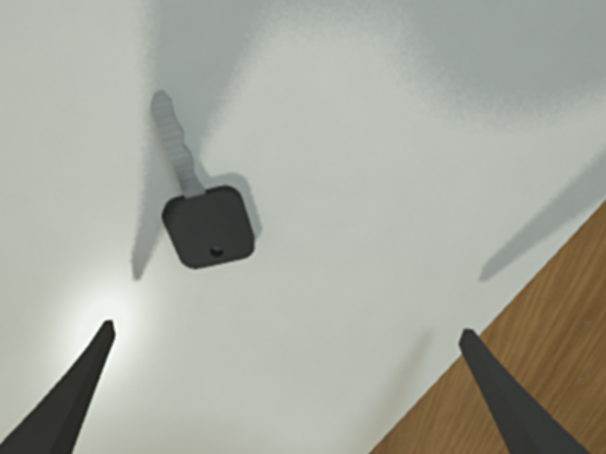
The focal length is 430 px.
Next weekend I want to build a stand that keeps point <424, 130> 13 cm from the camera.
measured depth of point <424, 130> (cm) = 12
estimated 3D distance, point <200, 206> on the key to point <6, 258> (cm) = 7
